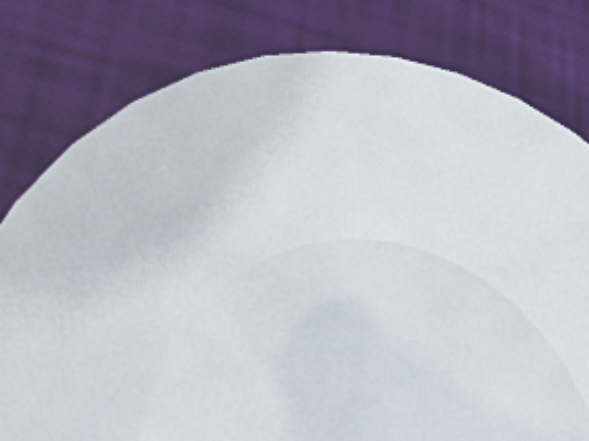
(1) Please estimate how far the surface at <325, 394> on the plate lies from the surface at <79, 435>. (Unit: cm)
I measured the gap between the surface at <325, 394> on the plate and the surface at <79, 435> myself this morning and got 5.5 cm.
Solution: 5.5 cm
